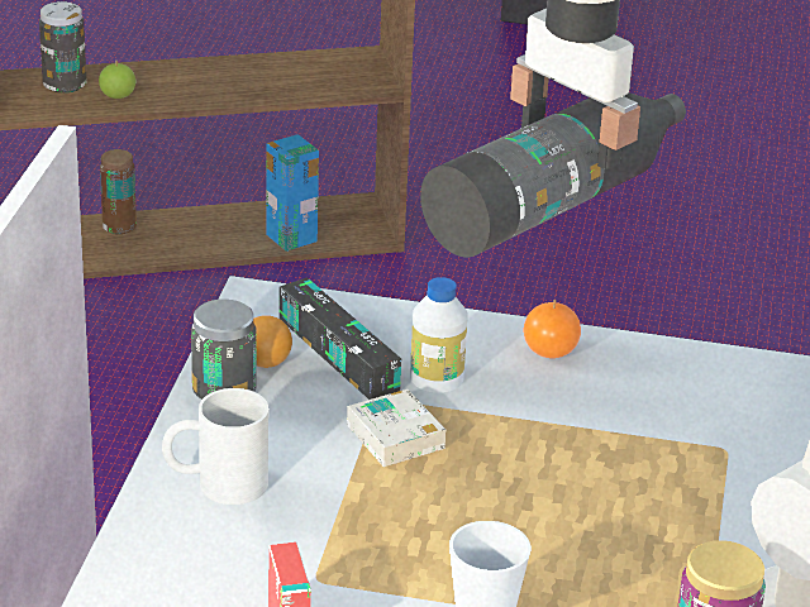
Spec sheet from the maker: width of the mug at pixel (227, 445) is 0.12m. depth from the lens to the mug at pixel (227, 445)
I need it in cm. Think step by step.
Physical size: about 12.0 cm (given)
Opposite edges: (162, 446), (267, 446)
Size in pixels = 267 - 162 = 105 px
Focal length: about 2170 px
Distance = focal length * physical size / size in pixels = 2170 * 12.0 / 105 = 248.0 cm
